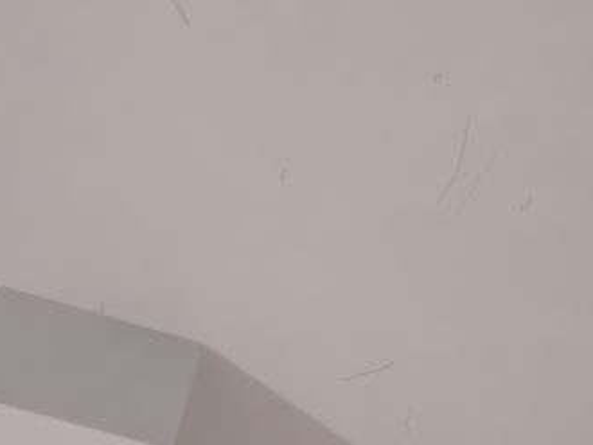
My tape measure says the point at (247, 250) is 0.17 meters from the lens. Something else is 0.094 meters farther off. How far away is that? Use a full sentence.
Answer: That would be 0.264 meters.
